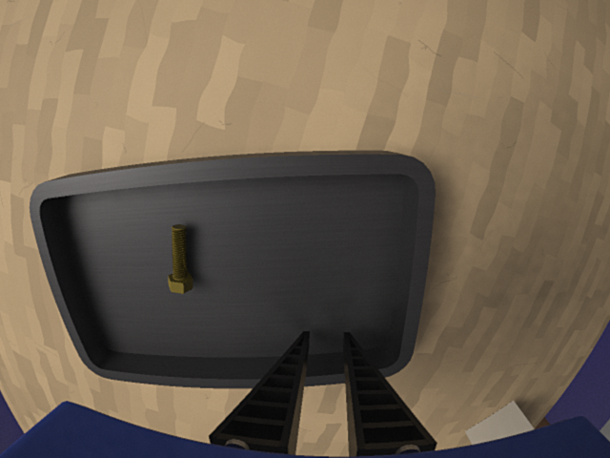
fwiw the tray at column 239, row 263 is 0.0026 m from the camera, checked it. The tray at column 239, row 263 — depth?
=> 0.0026 m can't be right. It looks like about 0.121 m.
